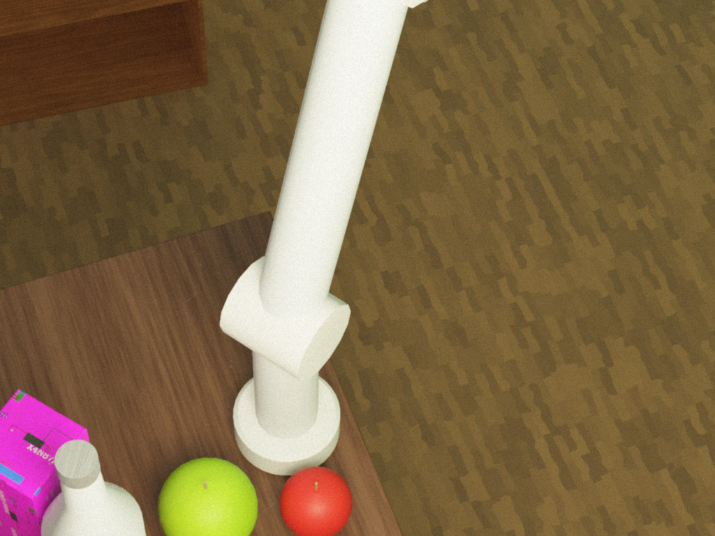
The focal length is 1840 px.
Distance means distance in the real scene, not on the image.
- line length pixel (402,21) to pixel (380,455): 1.26 m
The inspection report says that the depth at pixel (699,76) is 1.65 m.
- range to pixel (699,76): 1.65 m
